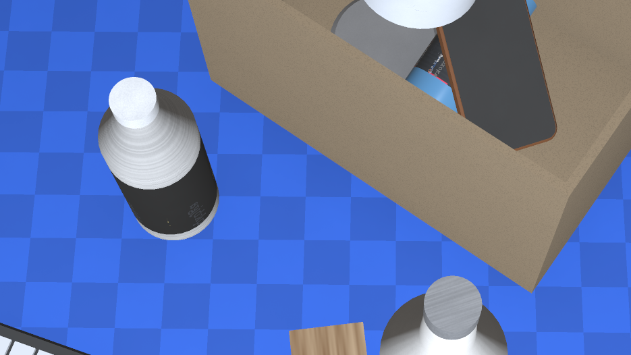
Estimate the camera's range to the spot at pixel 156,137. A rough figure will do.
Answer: About 0.9 metres from the camera.
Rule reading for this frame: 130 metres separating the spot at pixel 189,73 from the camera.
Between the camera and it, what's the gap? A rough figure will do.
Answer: That 130 metres doesn't fit this picture. I'd estimate 1.09 metres.
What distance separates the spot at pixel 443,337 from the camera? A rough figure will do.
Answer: The spot at pixel 443,337 sits about 0.72 metres away.
